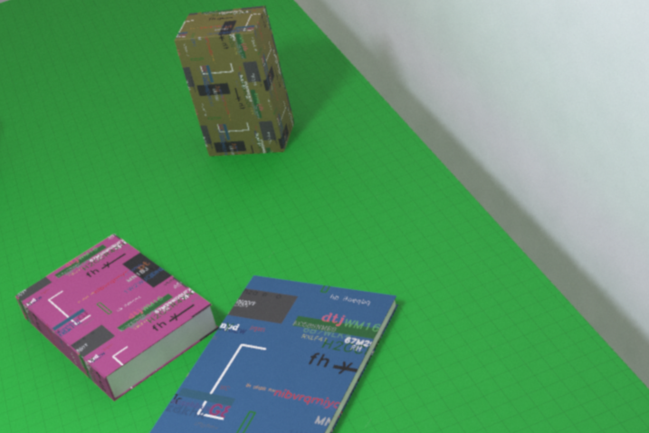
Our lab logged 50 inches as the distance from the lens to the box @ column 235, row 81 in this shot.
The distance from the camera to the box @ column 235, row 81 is 50 inches.
